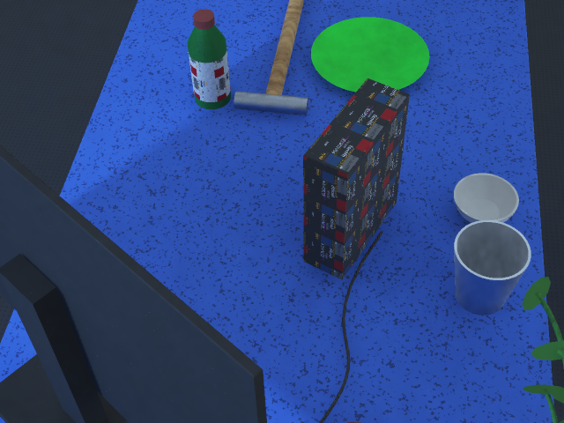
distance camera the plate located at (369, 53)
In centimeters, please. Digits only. 137.7
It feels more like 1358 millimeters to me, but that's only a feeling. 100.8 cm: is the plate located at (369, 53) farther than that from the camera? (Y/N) Y.
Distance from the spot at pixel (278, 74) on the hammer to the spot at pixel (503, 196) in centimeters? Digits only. 39.3
